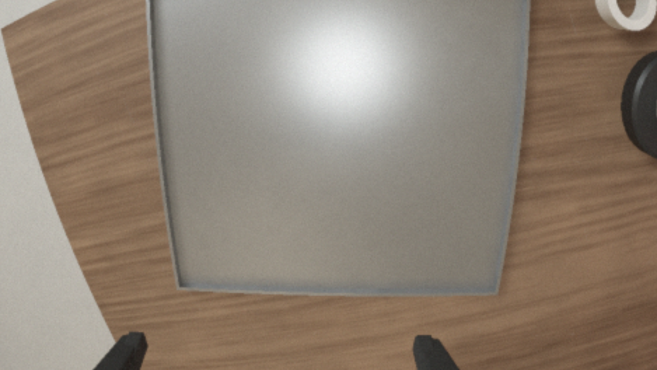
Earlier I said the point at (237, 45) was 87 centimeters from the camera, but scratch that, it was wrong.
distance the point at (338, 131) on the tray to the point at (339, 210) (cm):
6.2
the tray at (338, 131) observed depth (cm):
33.1
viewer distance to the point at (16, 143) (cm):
121.2
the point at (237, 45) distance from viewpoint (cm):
31.4
